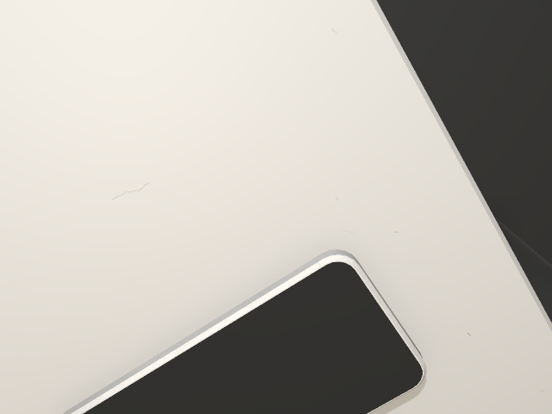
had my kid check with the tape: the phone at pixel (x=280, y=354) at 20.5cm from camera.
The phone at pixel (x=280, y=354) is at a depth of 20.5cm.
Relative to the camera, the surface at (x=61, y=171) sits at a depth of 19.1cm.
